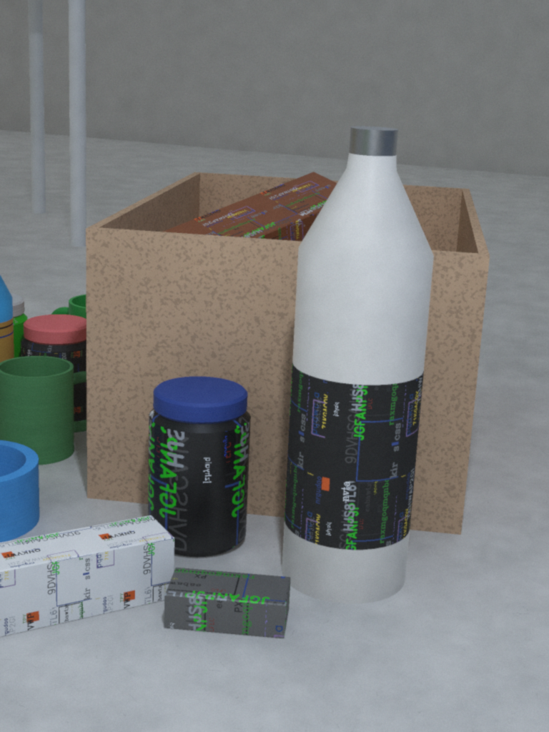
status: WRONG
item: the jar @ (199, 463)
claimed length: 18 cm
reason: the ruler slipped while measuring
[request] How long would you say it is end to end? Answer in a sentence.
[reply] The overall length of the jar @ (199, 463) works out to 13.2 cm.
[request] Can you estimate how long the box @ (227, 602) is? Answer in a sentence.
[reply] The overall length of the box @ (227, 602) works out to 7.8 cm.
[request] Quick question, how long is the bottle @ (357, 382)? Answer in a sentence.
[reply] The overall length of the bottle @ (357, 382) works out to 31.4 cm.
